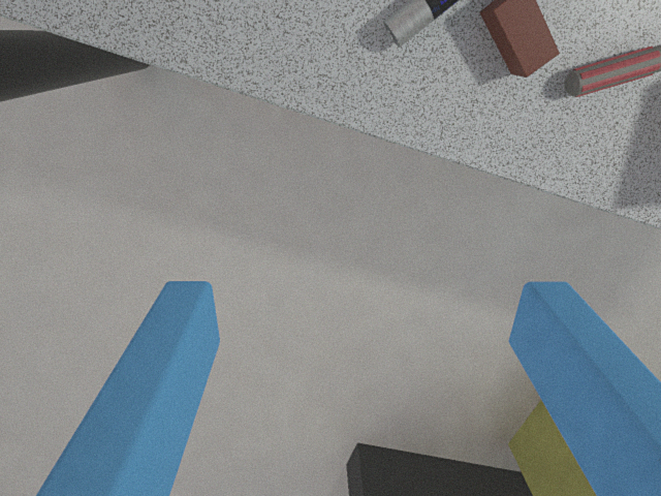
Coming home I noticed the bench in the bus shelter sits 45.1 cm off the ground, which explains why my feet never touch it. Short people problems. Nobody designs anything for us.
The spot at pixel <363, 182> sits 125.3 cm from the camera.
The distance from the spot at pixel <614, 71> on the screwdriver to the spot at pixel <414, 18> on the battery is 15.6 cm.
